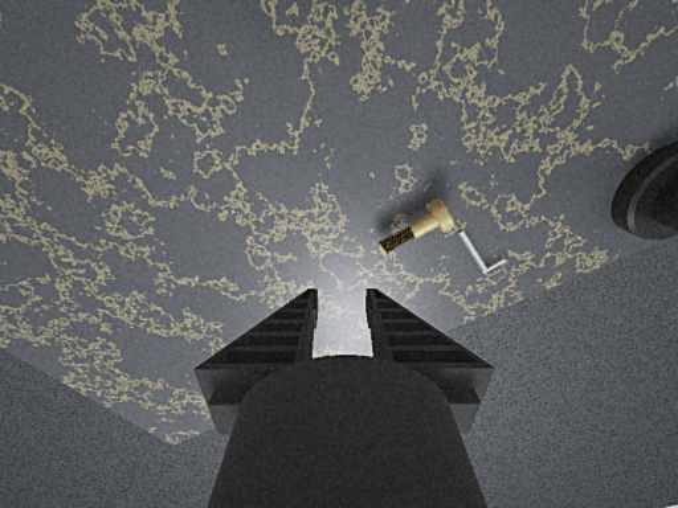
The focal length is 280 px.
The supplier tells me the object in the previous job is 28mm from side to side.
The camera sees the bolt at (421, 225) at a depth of 248mm.
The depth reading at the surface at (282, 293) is 306mm.
